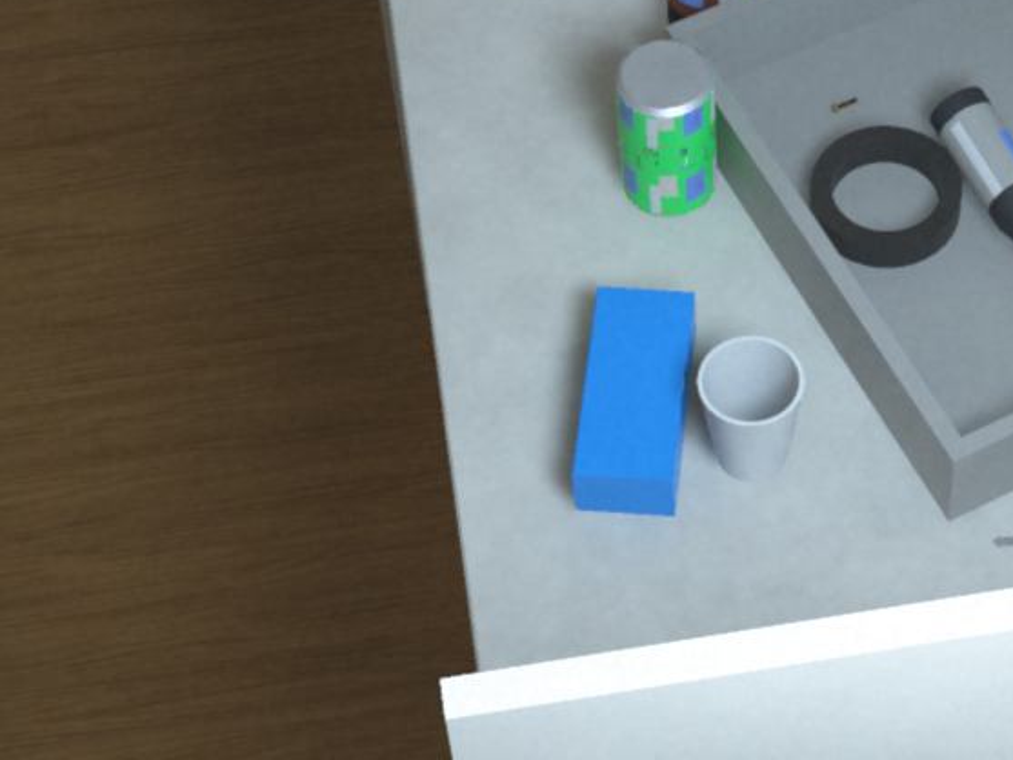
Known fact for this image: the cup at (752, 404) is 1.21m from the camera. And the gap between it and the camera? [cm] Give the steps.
Distance ≈ 121.0 cm (as stated)
So the depth is 121.0 cm.
